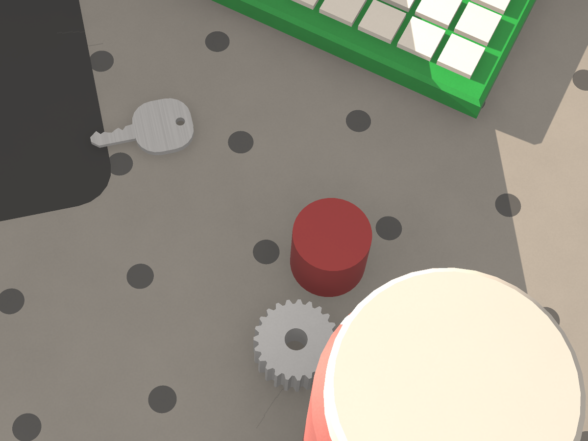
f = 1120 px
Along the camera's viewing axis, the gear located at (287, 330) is 17 inches out.
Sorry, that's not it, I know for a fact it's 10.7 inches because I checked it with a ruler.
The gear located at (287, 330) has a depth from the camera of 10.7 inches.
